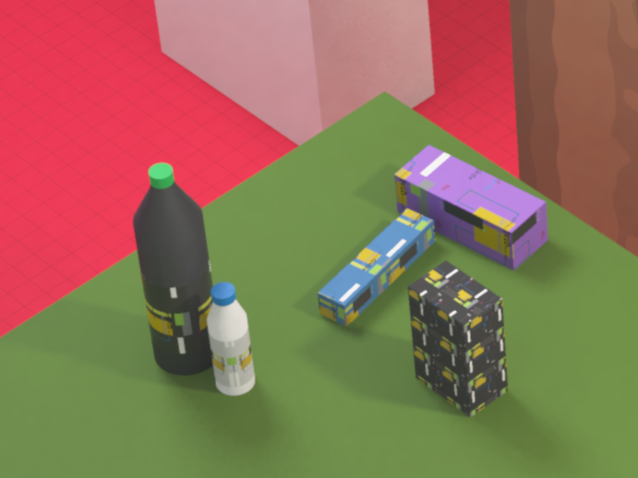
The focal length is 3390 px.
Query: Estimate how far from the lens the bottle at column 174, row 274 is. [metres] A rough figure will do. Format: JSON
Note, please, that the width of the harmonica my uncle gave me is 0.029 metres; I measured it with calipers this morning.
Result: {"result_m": 4.2}
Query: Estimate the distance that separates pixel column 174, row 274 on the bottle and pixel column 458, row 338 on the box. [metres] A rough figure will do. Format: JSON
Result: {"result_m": 0.4}
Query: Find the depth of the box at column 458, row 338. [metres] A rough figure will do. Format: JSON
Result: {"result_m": 4.2}
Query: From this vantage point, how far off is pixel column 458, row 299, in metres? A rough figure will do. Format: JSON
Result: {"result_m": 4.2}
